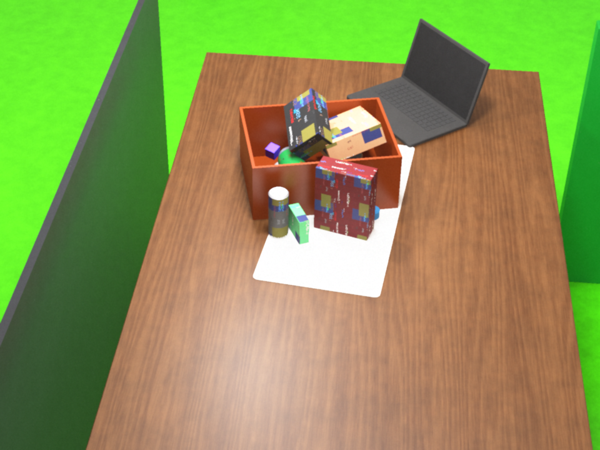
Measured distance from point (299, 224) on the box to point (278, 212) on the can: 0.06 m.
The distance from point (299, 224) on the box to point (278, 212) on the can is 0.06 m.
